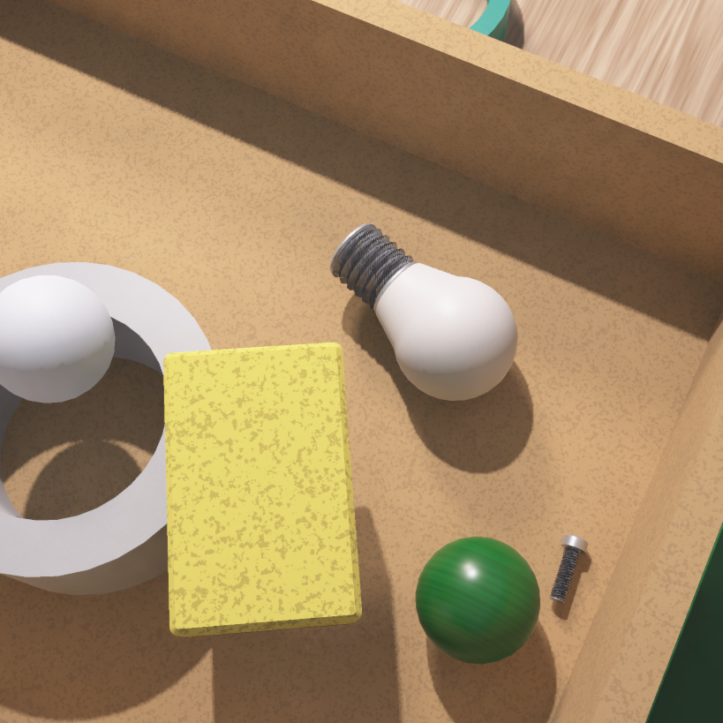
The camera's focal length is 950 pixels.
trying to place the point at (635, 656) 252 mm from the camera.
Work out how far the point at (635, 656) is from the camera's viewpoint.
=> around 267 mm
